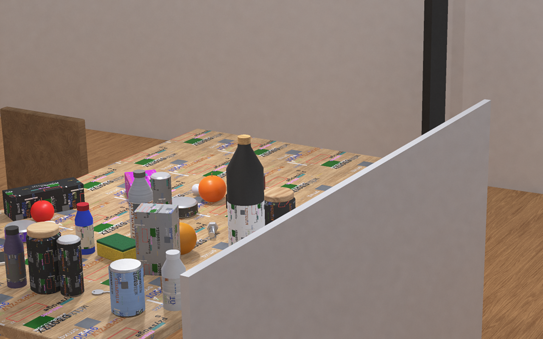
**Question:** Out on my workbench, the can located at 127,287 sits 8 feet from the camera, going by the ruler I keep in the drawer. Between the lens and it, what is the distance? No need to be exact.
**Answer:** 8 feet.

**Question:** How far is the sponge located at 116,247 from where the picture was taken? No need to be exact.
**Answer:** About 9 feet.

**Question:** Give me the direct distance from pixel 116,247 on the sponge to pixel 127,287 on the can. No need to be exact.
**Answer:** About 1 foot.

